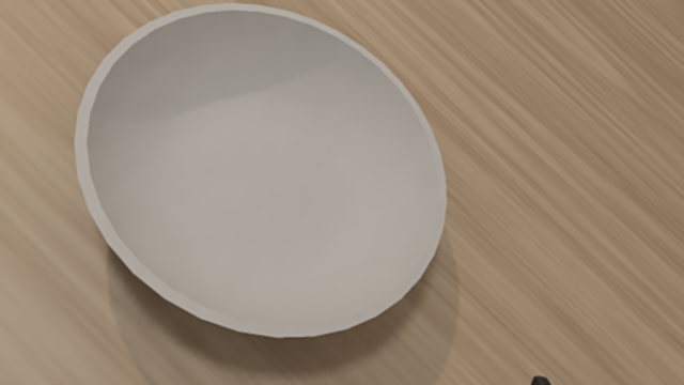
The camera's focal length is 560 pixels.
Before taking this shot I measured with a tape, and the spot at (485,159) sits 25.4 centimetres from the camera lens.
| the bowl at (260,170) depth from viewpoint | 20.3 centimetres |
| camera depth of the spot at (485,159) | 25.4 centimetres |
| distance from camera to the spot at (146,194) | 17.9 centimetres |
